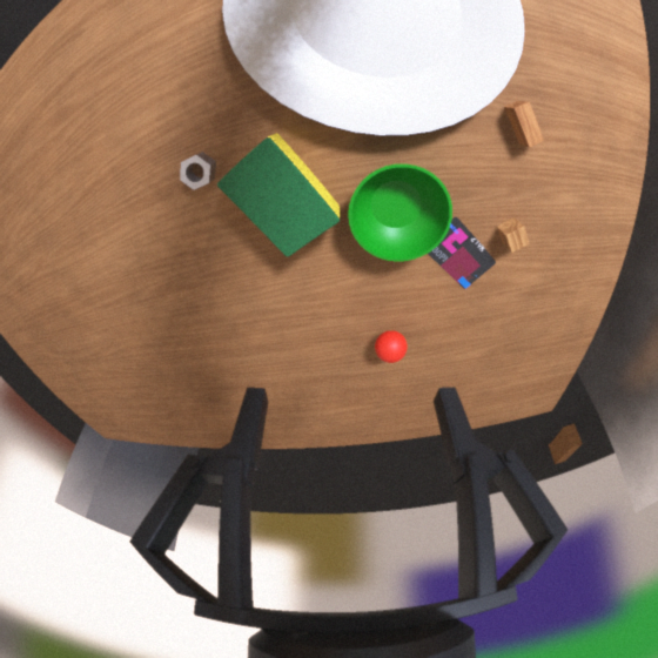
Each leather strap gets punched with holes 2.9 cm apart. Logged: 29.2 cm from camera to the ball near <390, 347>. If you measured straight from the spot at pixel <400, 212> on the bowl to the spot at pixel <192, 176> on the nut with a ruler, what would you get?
~17.1 cm
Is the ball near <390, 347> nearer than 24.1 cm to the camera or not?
no
